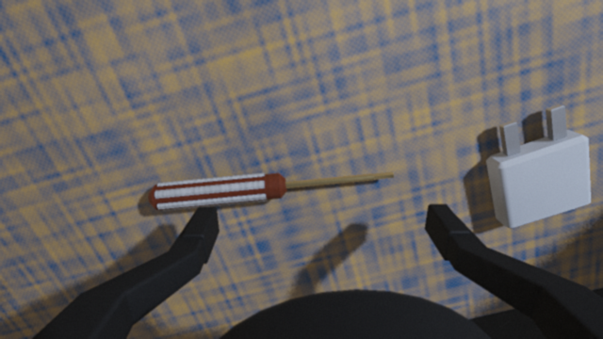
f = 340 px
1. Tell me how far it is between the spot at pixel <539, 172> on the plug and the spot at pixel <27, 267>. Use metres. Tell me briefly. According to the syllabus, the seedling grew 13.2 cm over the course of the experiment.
Around 0.274 meters.
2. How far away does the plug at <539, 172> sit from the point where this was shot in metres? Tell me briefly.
About 0.165 meters from the camera.
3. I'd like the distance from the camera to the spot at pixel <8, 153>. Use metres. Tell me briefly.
0.166 meters or so.
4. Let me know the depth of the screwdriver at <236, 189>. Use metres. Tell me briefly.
Depth: 0.163 meters.
